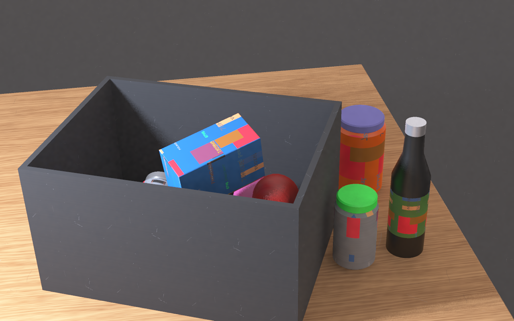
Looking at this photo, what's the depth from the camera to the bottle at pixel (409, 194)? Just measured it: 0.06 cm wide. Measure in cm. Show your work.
0.06 cm can't be right, so I'll go by the picture.
Real span: about 5.8 cm
Opposite edges: (390, 185), (429, 189)
Span in pixels = sqrt((429 - 390)^2 + (189 - 185)^2) = 39 px
Focal length: about 830 px
Depth = focal length * real span / span in pixels = 830 * 5.8 / 39 = 123.4 cm
